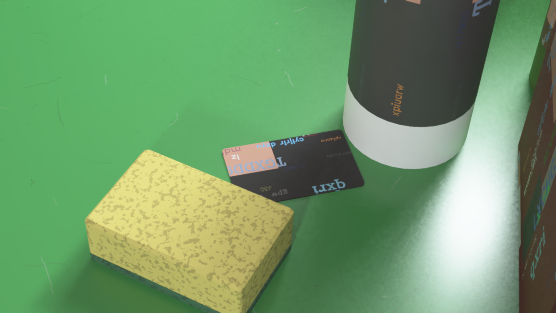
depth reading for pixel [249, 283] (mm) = 563
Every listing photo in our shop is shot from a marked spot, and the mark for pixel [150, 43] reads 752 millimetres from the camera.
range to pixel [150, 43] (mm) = 752
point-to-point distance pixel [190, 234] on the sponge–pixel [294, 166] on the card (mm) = 117
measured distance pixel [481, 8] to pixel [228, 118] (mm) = 203
